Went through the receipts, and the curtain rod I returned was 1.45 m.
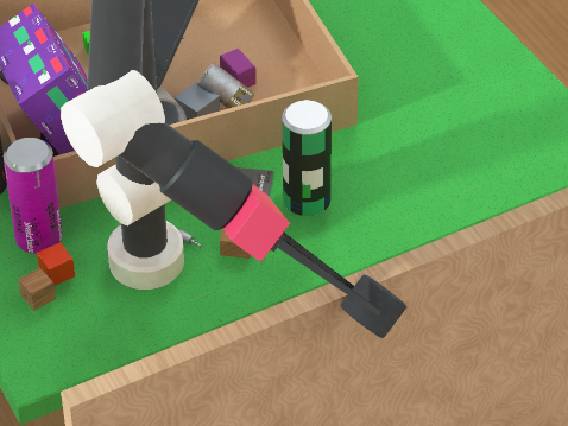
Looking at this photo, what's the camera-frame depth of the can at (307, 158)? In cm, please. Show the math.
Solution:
Real size ≈ 5.1 cm
Opposite edges: (283, 158), (330, 158)
Apparent size = 330 - 283 = 47 px
Focal length ≈ 1940 px
Distance = focal length * real size / apparent size = 1940 * 5.1 / 47 = 210.5 cm
